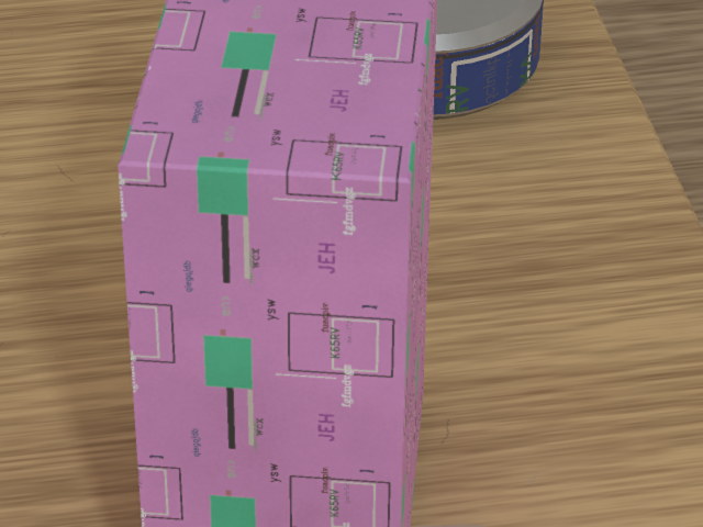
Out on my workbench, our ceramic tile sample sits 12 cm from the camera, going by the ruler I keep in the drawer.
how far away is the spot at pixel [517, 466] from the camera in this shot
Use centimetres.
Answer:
67.5
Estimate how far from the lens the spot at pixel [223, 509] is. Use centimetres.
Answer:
58.4
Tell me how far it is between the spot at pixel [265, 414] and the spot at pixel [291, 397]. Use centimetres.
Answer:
0.9
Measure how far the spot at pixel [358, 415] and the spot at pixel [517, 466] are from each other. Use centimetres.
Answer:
12.6
